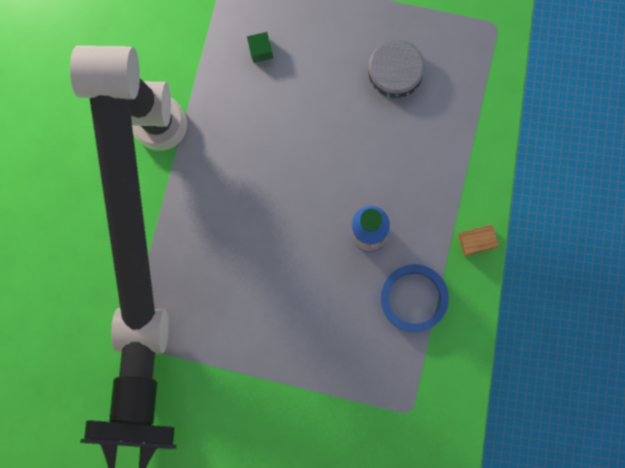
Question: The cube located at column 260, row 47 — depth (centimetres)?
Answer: 139.2 centimetres or so.

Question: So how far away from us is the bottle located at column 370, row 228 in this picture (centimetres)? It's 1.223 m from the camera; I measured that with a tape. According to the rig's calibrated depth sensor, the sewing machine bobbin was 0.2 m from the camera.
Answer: The camera is 122.3 centimetres from the bottle located at column 370, row 228.

